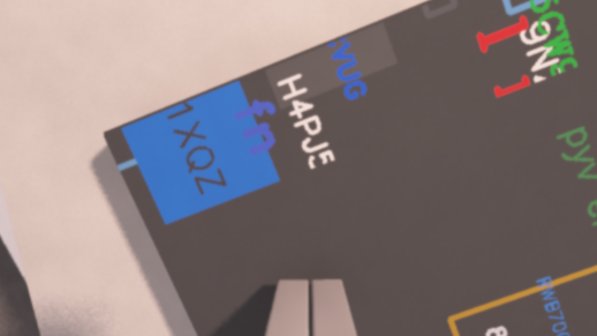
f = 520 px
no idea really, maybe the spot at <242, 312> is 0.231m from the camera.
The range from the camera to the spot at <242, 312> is 0.175m.
